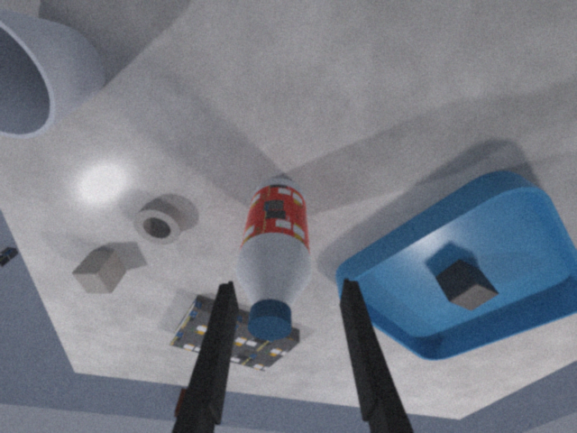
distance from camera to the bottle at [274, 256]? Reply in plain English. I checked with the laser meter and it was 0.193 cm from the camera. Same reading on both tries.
Roughly 0.193 m. The 0.193 cm figure must have the wrong number or unit.
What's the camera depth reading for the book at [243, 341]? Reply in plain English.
It's 0.446 m away.
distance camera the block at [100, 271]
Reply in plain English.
0.326 m from the camera.
